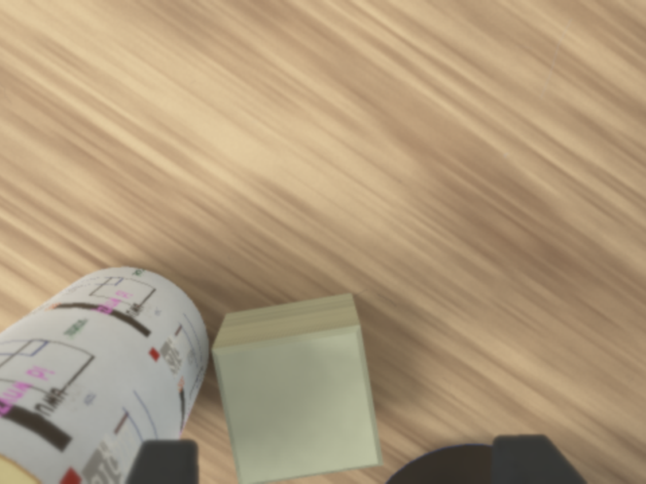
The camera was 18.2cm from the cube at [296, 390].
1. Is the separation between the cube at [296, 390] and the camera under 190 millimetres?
Yes.
